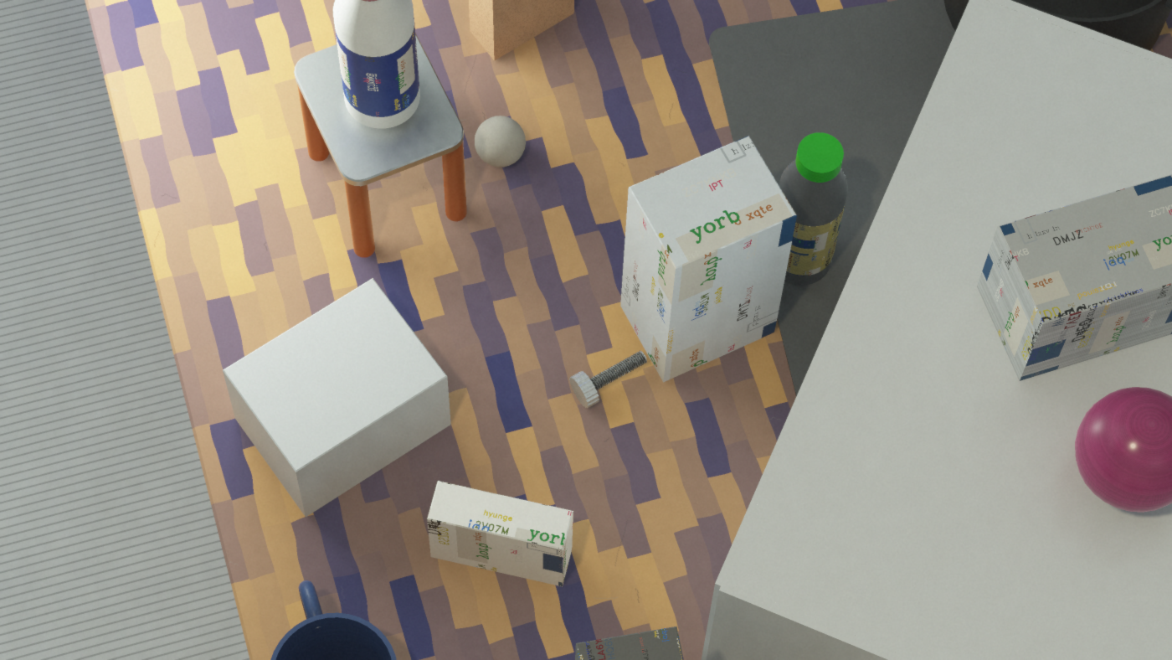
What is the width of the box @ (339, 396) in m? 0.13 m
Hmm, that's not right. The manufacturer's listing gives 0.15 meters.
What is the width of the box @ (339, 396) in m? 0.15 m
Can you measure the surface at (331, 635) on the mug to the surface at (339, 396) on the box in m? 0.18 m
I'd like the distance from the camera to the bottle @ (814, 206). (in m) 1.95 m
